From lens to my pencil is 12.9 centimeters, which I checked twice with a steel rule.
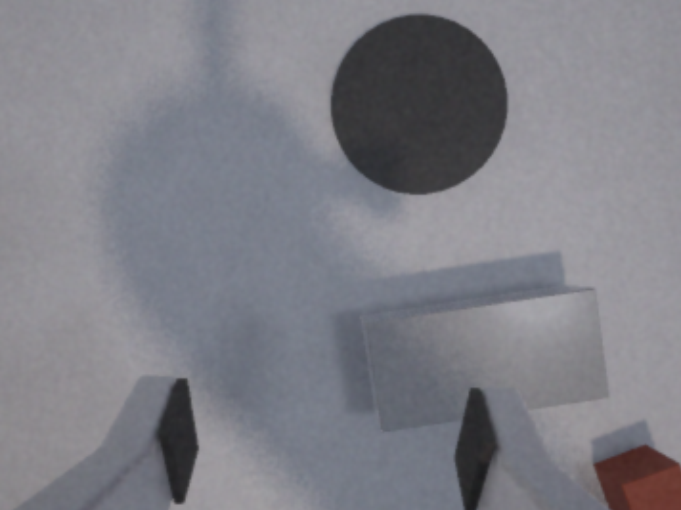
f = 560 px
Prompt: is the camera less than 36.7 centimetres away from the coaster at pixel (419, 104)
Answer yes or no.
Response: Yes

